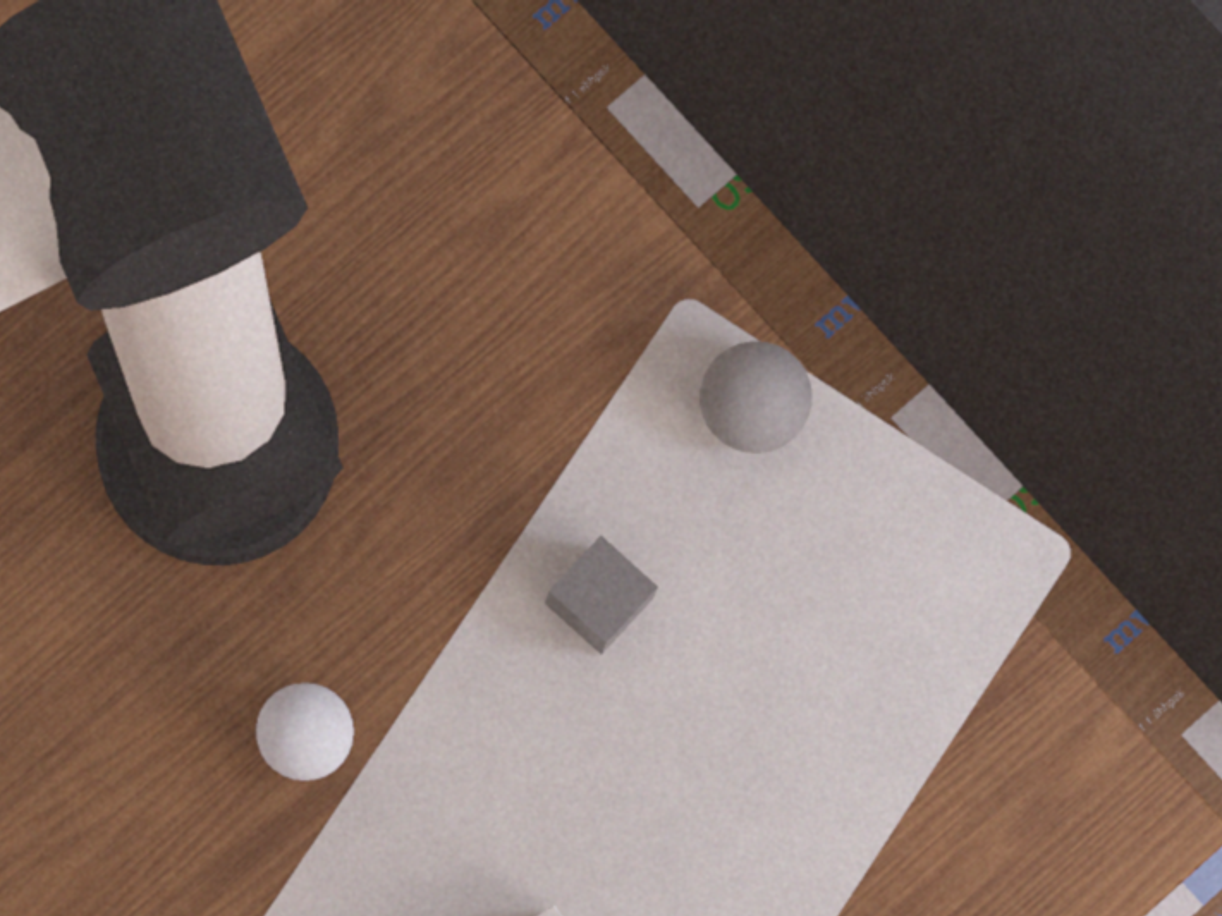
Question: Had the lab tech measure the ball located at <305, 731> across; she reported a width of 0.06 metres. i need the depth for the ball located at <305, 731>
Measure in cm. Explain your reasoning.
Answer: Actual size = 6.0 cm (as stated)
Edges: (256, 732), (351, 732)
Apparent size = 351 - 256 = 95 px
Focal length ≈ 4720 px
Distance from the camera = focal length × actual size / apparent size = 4720 × 6.0 / 95 = 298.1 cm
